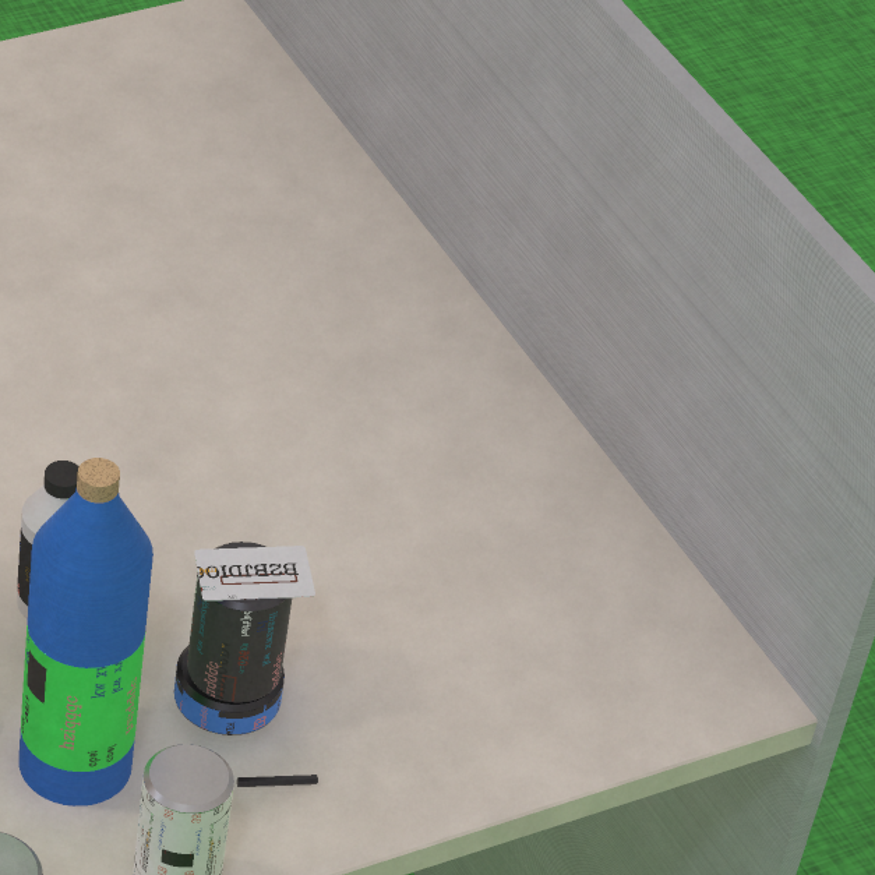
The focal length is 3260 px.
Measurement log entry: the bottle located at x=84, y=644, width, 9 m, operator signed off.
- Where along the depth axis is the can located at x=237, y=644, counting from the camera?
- Around 248 cm.
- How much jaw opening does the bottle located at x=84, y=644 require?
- About 9 cm, going by the photo. Is 9 m a typo?
